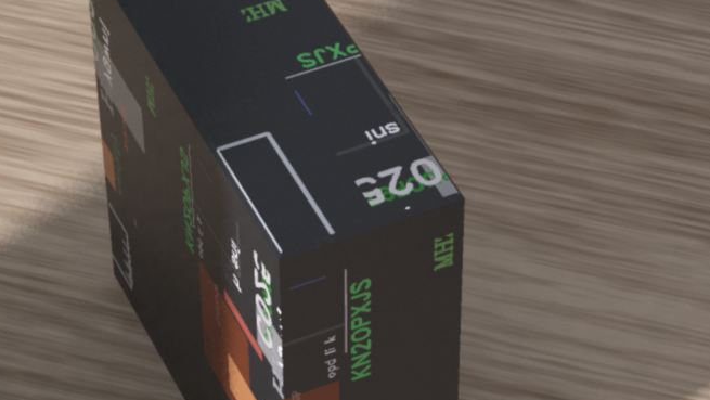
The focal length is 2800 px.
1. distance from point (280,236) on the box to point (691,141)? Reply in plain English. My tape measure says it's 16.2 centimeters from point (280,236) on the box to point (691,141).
It comes to 16.2 centimeters.
